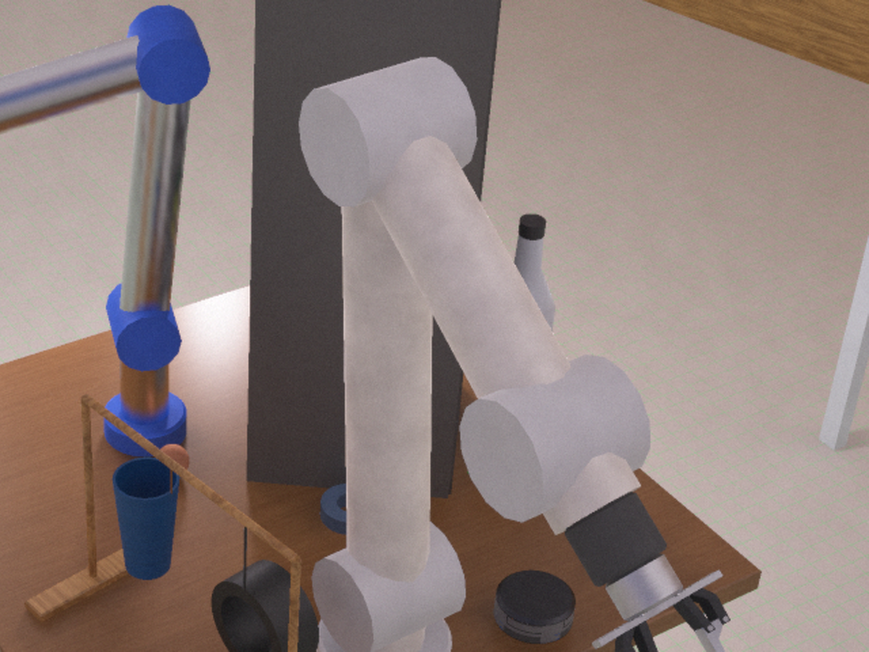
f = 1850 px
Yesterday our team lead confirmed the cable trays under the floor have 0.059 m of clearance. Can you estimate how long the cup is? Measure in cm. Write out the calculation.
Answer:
Depth ~ 186.4 cm
Edge pixels: (145, 458), (145, 579)
Span in the image = 579 - 458 = 121 px
Physical span = depth * span in the image / focal length = 186.4 * 121 / 1850 = 12.2 cm
